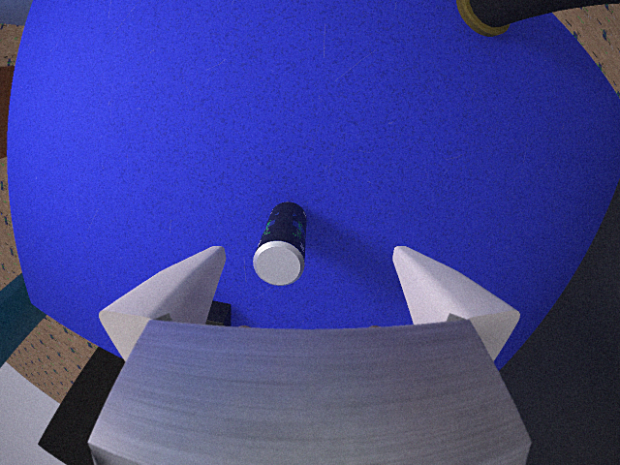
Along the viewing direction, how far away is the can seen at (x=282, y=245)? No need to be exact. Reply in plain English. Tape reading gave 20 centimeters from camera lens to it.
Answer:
I'll go with the given 20 centimeters.
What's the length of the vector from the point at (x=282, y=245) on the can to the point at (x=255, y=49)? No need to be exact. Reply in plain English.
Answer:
It comes to 19 centimeters.
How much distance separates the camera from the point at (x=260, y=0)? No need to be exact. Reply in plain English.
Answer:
The camera is 20 centimeters from the point at (x=260, y=0).
